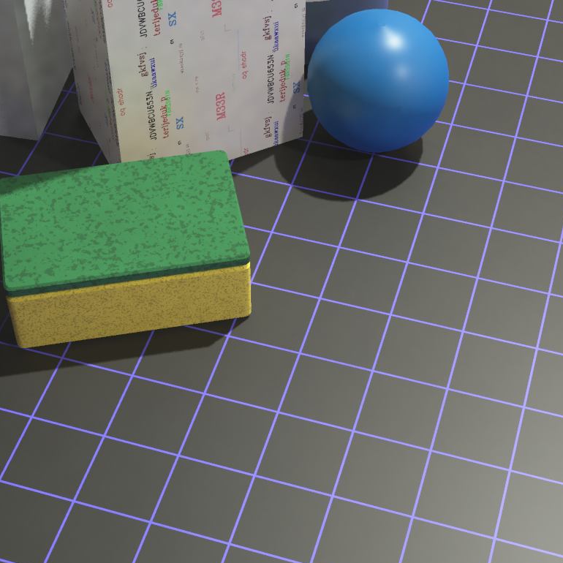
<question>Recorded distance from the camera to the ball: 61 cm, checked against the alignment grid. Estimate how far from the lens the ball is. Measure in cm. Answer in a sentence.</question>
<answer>The ball is at a depth of 61 cm.</answer>
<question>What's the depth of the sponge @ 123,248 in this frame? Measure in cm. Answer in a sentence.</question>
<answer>Seen from the camera, the sponge @ 123,248 lies at a depth of 56.4 cm.</answer>
